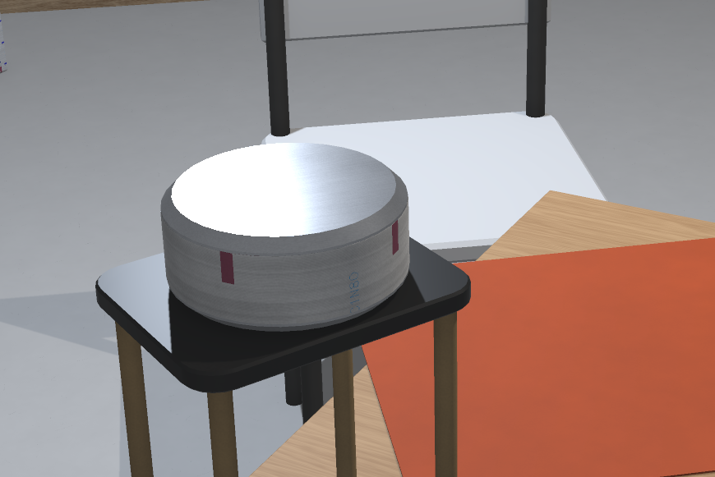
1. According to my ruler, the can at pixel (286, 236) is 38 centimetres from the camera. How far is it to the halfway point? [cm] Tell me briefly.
That would be 19 centimetres.
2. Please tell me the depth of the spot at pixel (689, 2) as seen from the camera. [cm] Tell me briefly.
The depth is 311.1 centimetres.
